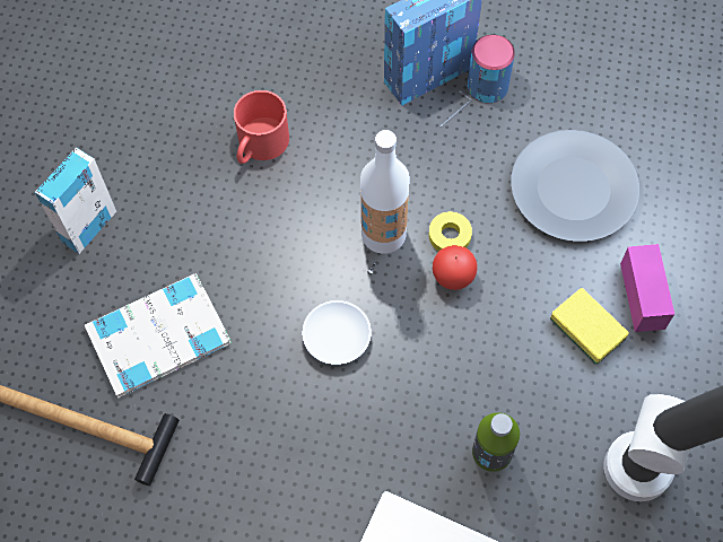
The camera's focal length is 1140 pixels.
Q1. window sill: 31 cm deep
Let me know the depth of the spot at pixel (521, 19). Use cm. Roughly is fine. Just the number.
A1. 212

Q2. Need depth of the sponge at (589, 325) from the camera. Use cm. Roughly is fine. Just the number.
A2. 183

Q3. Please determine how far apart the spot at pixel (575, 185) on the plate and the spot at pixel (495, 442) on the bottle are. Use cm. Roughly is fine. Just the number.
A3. 53

